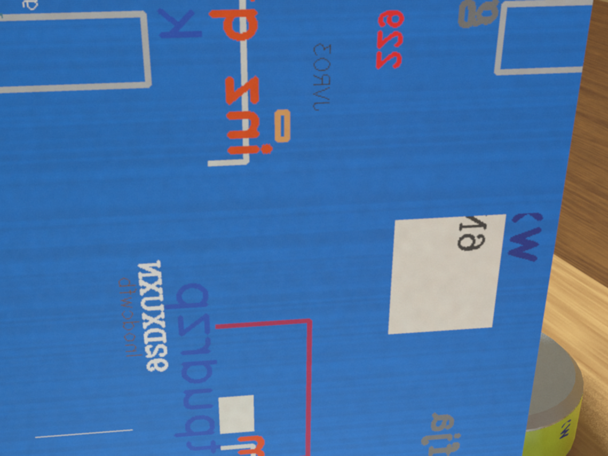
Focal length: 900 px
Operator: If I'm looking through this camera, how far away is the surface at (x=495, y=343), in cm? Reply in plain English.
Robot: It's 27.7 cm away.
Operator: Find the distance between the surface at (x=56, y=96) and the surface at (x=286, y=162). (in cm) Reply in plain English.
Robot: About 6.1 cm.
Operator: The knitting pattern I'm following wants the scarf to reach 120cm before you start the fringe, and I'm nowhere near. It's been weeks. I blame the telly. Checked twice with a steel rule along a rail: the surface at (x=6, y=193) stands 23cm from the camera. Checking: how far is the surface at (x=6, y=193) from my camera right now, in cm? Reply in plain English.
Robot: The camera is 23 cm from the surface at (x=6, y=193).
